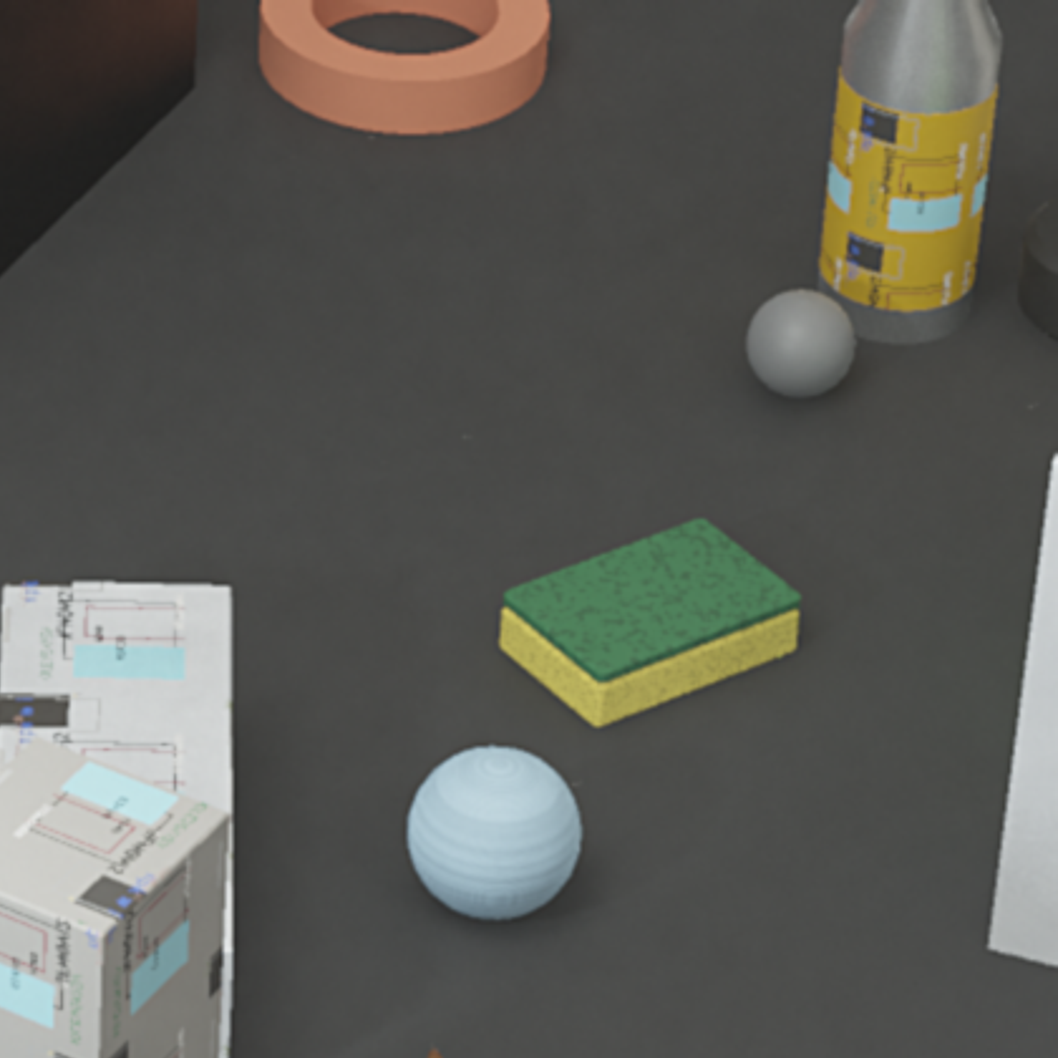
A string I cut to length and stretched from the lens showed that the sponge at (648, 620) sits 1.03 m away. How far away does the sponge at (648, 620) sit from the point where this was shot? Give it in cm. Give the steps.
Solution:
Depth ≈ 103.0 cm (as stated)
There's nothing to calculate: the depth is 103.0 cm.
